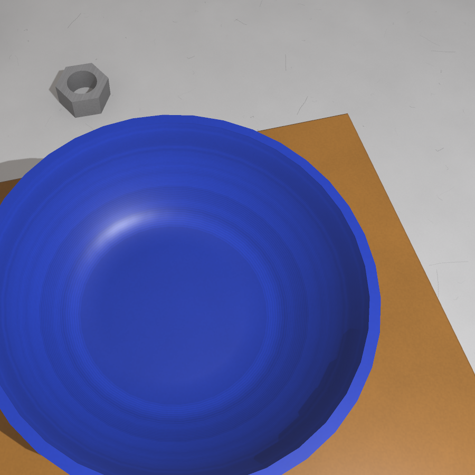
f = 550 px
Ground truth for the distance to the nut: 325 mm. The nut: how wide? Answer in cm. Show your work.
Distance from the camera ≈ 32.5 cm (from the question)
Opposite edges: (57, 94), (109, 86)
Size in pixels = √((109 - 57)² + (94 - 86)²) = 53 px
Physical size = distance from the camera × size in pixels / focal length = 32.5 × 53 / 550 = 3.1 cm
